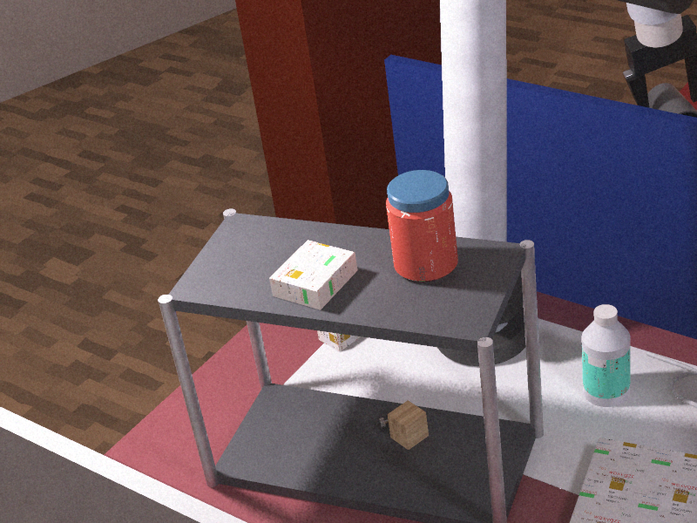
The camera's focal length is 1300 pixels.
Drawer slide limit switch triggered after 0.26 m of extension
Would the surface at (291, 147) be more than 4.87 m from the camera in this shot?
no
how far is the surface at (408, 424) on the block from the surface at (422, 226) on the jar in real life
It comes to 0.34 m.
